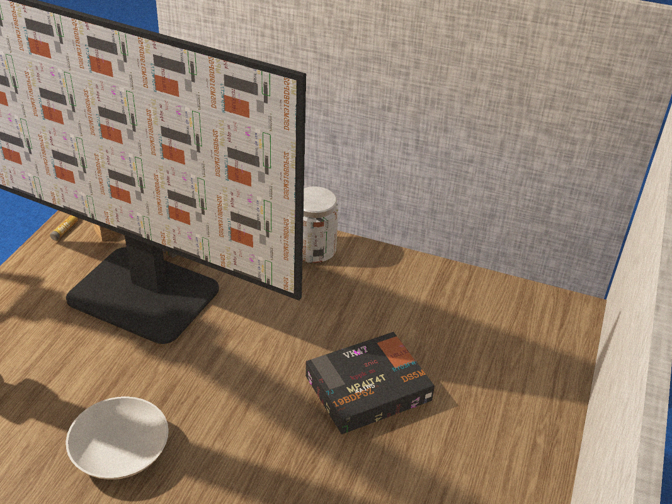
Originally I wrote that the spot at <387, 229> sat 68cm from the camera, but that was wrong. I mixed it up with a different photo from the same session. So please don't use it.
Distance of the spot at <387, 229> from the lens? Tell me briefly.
The depth of the spot at <387, 229> is 195.5cm.

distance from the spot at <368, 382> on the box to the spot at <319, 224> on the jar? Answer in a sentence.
The direct distance between the spot at <368, 382> on the box and the spot at <319, 224> on the jar works out to 32.2cm.

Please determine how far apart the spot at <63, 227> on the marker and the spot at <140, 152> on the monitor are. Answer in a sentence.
The direct distance between the spot at <63, 227> on the marker and the spot at <140, 152> on the monitor works out to 39.9cm.

